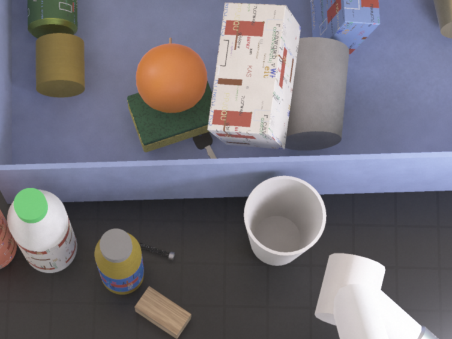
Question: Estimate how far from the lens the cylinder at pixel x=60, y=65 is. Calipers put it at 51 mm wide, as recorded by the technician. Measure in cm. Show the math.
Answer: Actual size = 5.1 cm (given)
Endpoints: (36, 65), (84, 65)
Apparent size = 84 - 36 = 48 px
Focal length ~ 1170 px
Distance = focal length * actual size / apparent size = 1170 * 5.1 / 48 = 124.3 cm
